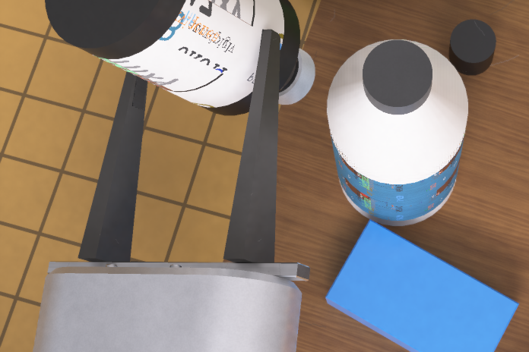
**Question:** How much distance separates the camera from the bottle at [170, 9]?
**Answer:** About 57.9 cm.

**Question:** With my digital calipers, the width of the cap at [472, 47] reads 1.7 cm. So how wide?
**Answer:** 1.7 cm

